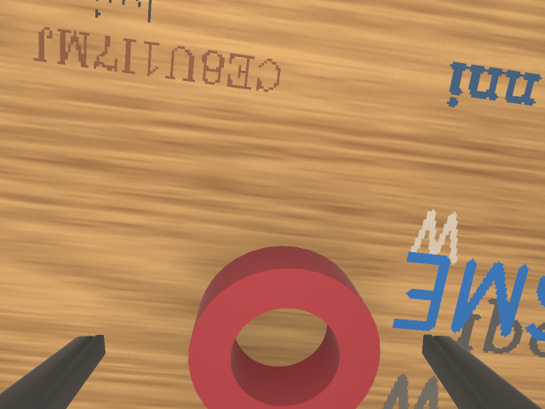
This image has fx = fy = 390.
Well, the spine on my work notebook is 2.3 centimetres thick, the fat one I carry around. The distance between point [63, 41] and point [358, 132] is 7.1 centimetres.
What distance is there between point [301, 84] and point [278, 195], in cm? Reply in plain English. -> 2.7 centimetres
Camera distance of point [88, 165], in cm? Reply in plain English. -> 9.4 centimetres.
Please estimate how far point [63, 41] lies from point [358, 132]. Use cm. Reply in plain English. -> Straight line: 7.1 centimetres.
